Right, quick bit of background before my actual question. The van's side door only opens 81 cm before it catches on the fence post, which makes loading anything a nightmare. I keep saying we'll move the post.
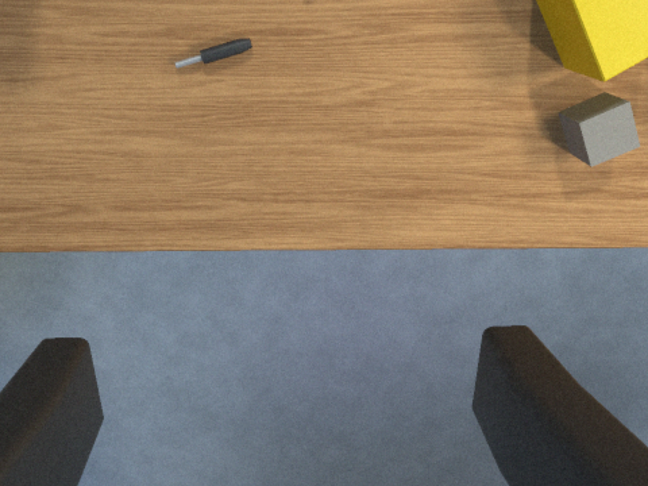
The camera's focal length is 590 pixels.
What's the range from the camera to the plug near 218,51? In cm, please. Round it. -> 36 cm.
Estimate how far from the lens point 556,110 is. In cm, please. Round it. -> I'd say 40 cm.
